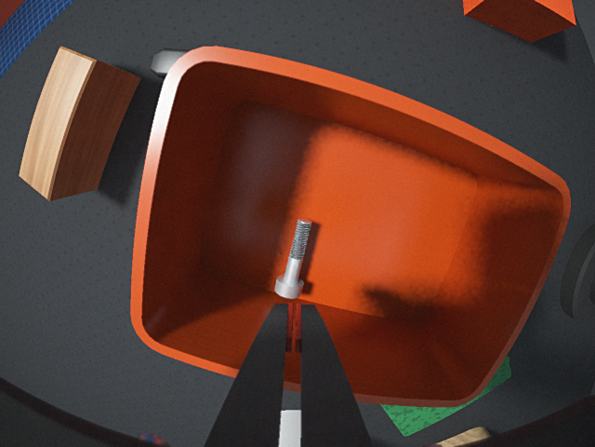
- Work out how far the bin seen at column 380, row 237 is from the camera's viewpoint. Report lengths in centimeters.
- ~16.2 centimetres
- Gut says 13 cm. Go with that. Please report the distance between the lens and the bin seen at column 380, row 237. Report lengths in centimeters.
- ~16.2 centimetres
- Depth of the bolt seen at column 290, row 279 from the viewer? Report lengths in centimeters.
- ~15.6 centimetres
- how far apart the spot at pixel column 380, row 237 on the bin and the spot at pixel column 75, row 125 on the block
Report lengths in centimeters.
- ~17.4 centimetres
